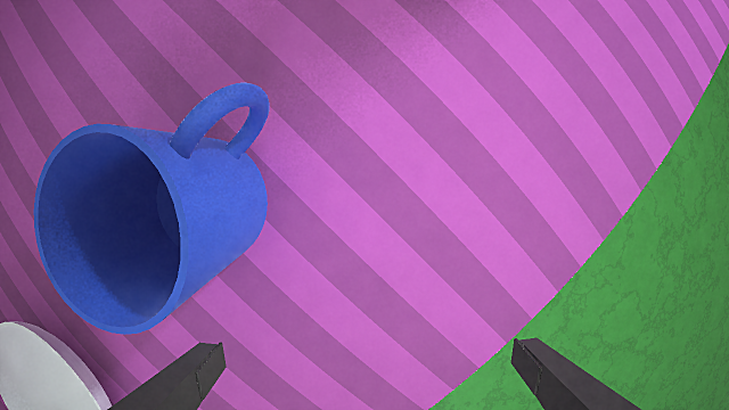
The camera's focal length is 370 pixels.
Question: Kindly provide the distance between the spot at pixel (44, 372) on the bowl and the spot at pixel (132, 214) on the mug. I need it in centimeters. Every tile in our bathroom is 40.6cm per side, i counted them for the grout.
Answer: The Euclidean distance from the spot at pixel (44, 372) on the bowl to the spot at pixel (132, 214) on the mug measures 23.2cm.

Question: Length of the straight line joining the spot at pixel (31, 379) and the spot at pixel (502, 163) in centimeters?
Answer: Measured point to point, the spot at pixel (31, 379) and the spot at pixel (502, 163) are 45.4cm apart.

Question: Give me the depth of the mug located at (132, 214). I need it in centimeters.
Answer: The z-distance from the camera to the mug located at (132, 214) is 18cm.

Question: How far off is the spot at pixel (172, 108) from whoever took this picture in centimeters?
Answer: In camera coordinates, the spot at pixel (172, 108) has a depth of 20.6cm.

